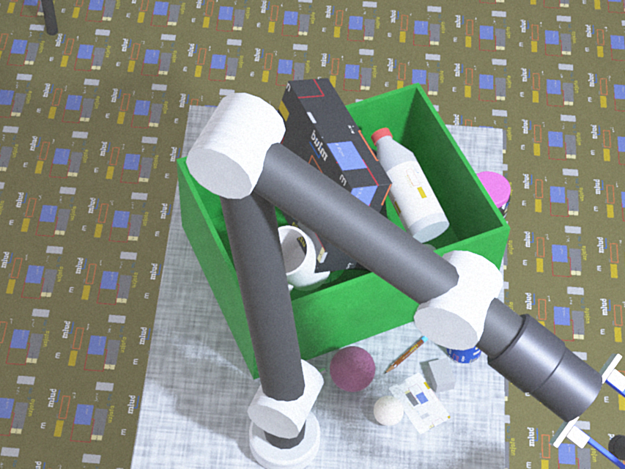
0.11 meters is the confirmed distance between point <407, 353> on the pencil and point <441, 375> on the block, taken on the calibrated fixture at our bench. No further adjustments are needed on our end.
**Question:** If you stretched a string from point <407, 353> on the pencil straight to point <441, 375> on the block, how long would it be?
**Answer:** 0.11 meters.

